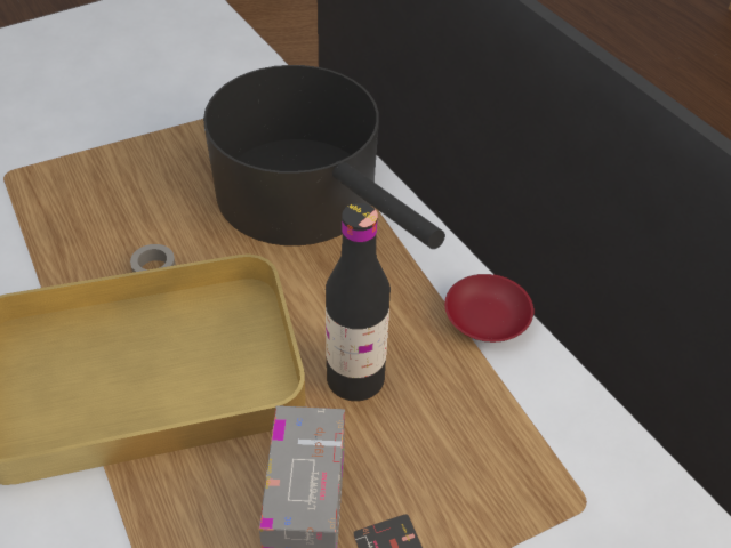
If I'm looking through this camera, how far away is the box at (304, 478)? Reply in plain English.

Seen from the camera, the box at (304, 478) lies at a depth of 30.1 inches.

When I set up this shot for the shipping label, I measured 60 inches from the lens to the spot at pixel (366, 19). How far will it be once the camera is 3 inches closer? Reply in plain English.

It works out to 57 inches.

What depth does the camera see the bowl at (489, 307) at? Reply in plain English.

The bowl at (489, 307) is at a depth of 39.2 inches.

